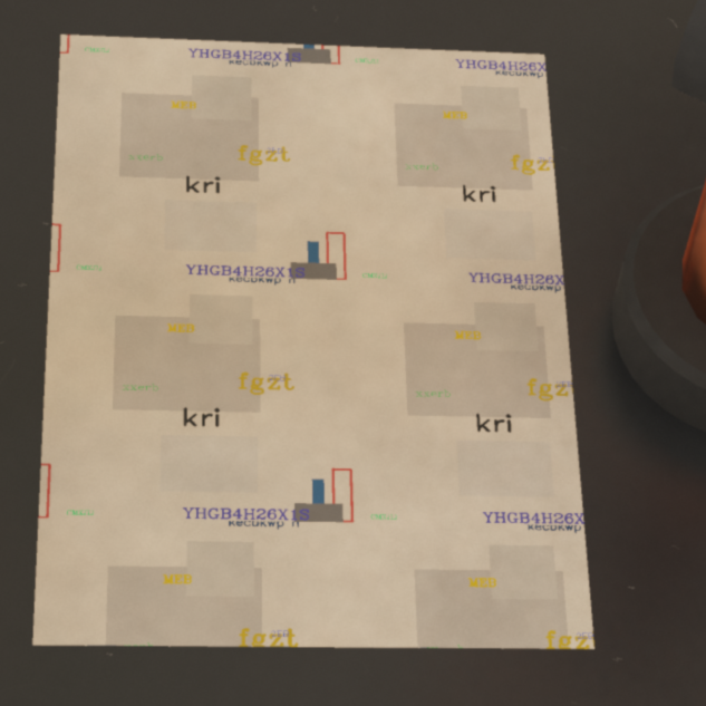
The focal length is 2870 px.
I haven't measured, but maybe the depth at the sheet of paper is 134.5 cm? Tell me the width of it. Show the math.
Depth ≈ 115.7 cm
Opposite edges: (47, 340), (568, 343)
Apparent span = sqrt((568 - 47)^2 + (343 - 340)^2) = 521 px
Physical span = depth * apparent span / focal length = 115.7 * 521 / 2870 = 21.0 cm
